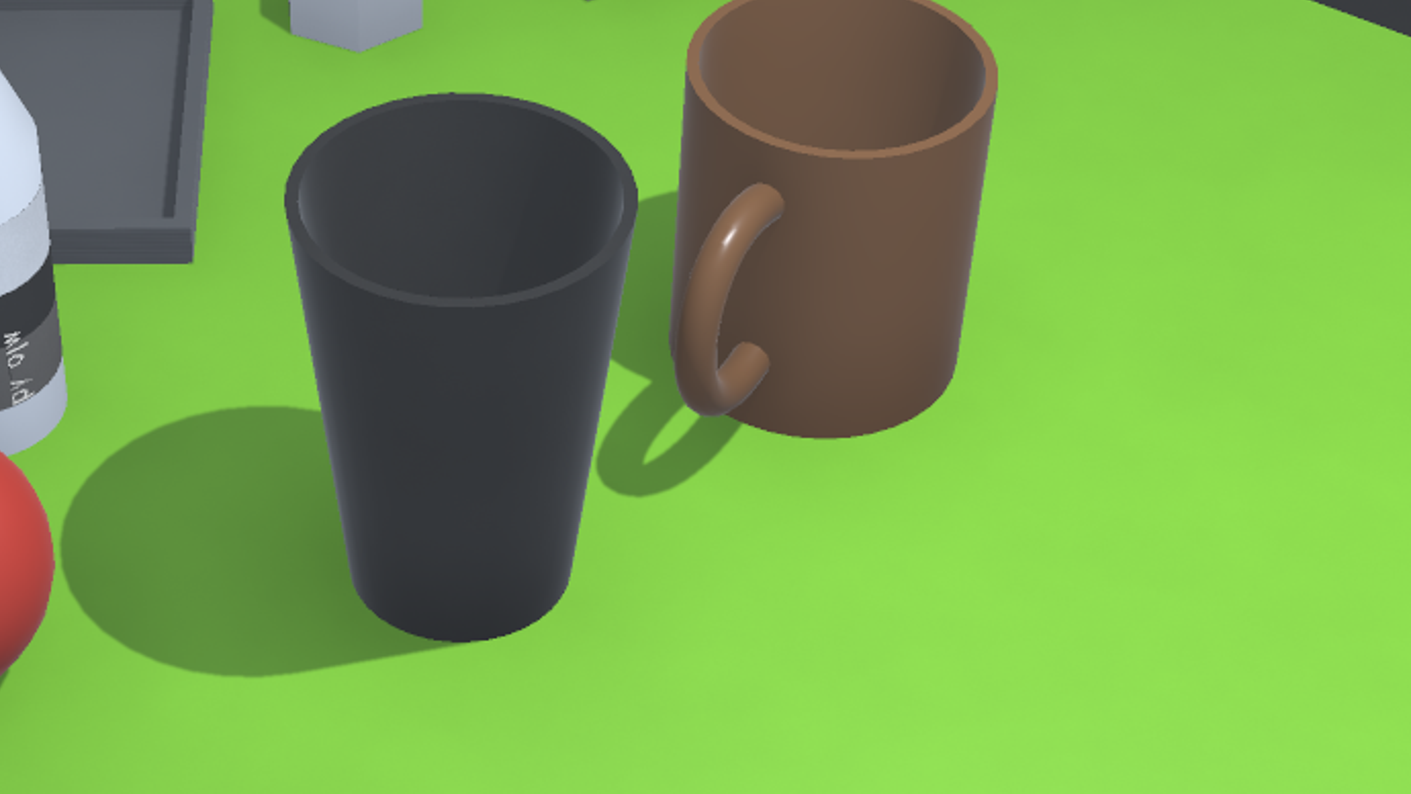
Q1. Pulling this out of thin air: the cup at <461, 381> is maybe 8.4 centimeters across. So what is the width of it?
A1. 6.5 centimeters

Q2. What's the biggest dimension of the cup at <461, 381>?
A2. 12.3 centimeters

